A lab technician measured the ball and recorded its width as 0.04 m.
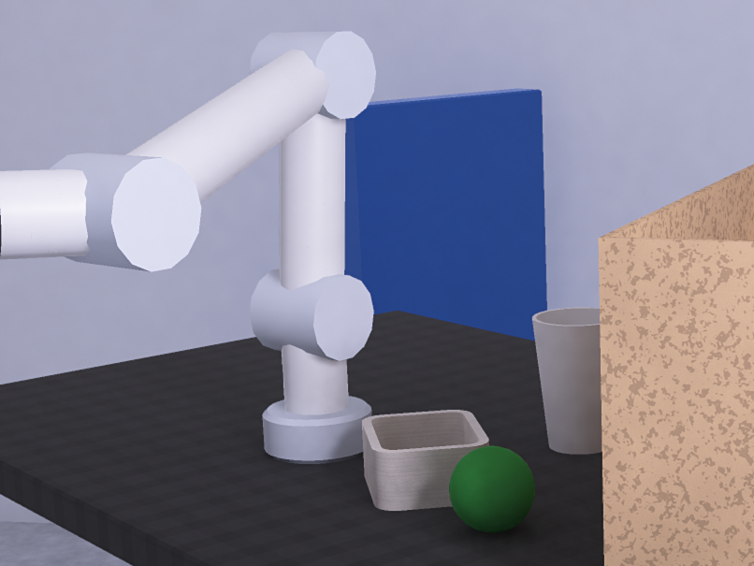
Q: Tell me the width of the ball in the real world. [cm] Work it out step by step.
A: Actual span = 4.0 cm (your figure)
So the width is 4.0 cm.
